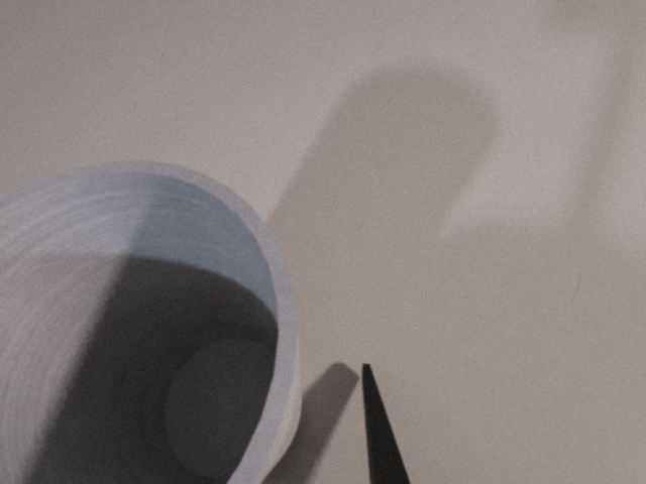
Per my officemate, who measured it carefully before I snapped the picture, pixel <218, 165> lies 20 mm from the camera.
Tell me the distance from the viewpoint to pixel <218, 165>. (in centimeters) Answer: That 20 mm doesn't fit this picture. I'd estimate 20.3 cm.
